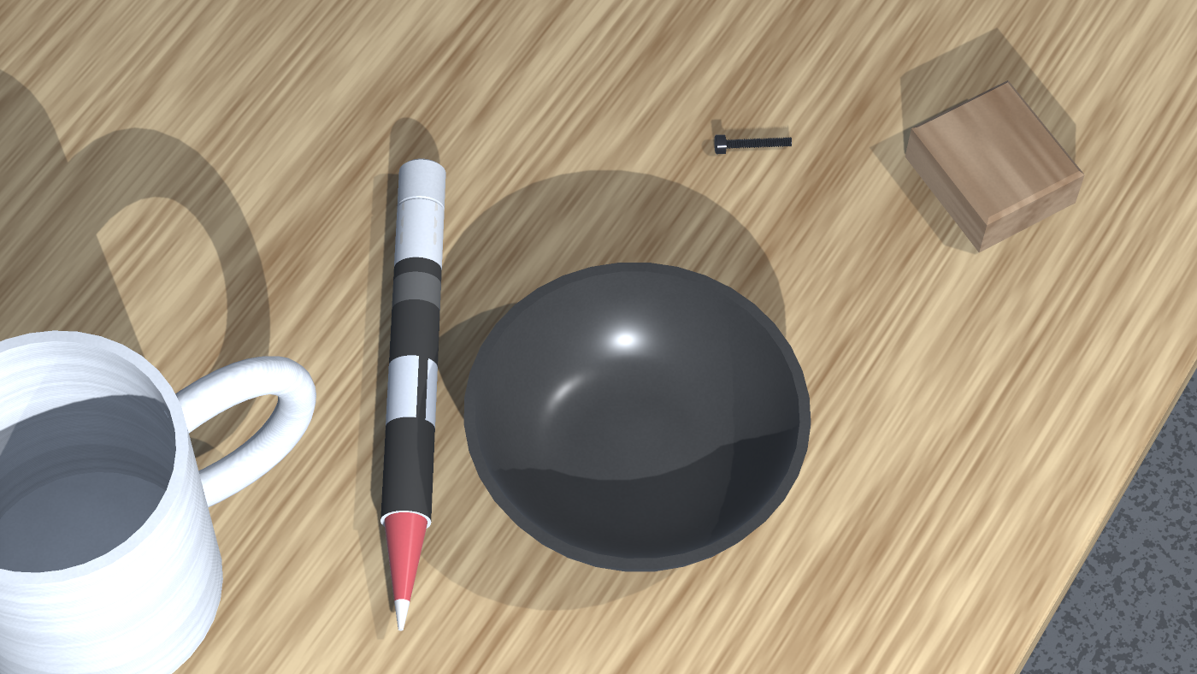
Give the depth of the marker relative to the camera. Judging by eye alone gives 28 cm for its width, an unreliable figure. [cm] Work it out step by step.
Real size: about 1.3 cm
Edge pixels: (387, 393), (436, 395)
Size in the image = sqrt((436 - 387)^2 + (395 - 393)^2) = 49 px
Focal length: about 2550 px
Depth = focal length * real size / size in the image = 2550 * 1.3 / 49 = 67.7 cm
